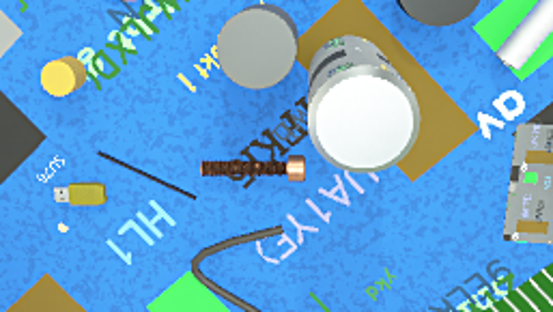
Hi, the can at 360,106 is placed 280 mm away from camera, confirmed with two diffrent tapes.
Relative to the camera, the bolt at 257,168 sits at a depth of 418 mm.
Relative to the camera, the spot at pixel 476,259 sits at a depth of 443 mm.
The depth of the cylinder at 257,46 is 352 mm.
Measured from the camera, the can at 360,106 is 280 mm away.
